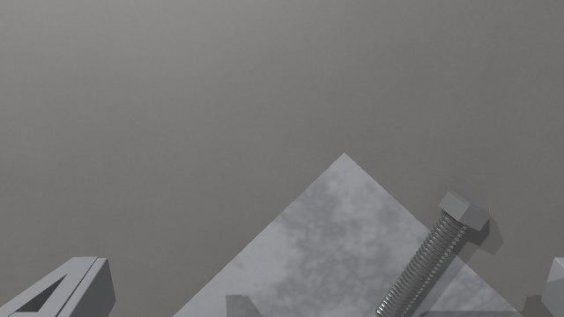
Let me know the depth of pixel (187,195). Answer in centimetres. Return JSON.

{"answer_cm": 12.1}

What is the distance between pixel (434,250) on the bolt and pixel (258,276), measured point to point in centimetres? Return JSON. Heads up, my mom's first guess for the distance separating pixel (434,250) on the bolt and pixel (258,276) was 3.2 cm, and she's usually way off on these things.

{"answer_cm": 5.5}

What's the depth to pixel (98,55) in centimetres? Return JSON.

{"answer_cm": 10.6}

